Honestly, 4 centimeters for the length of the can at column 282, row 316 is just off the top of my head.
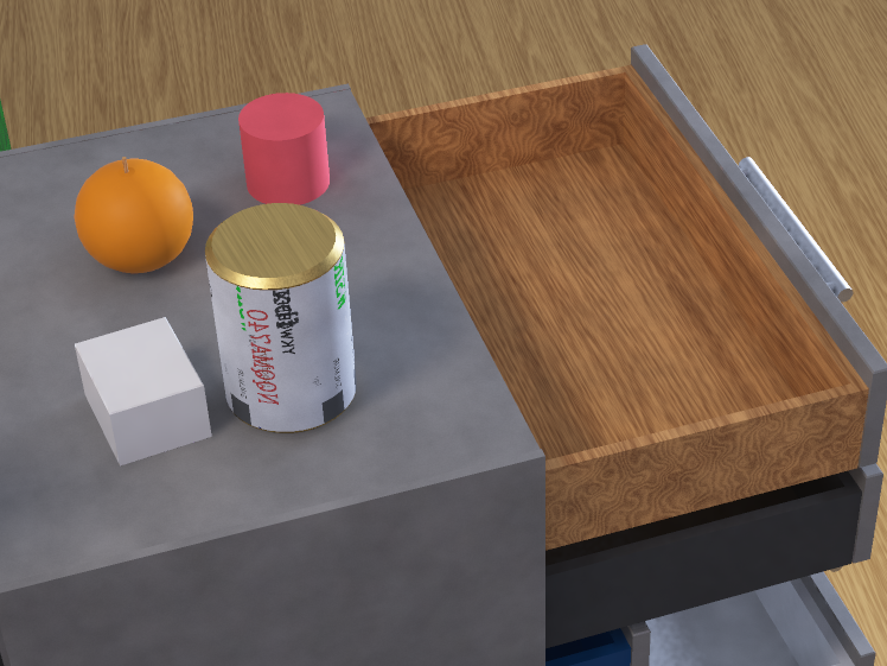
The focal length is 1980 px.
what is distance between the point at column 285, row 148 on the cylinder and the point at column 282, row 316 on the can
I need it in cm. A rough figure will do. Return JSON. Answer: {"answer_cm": 22}
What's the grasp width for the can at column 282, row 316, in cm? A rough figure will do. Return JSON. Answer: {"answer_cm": 7}
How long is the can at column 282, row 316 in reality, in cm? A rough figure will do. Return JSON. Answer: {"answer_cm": 13}
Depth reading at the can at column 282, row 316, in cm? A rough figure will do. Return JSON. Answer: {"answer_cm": 104}
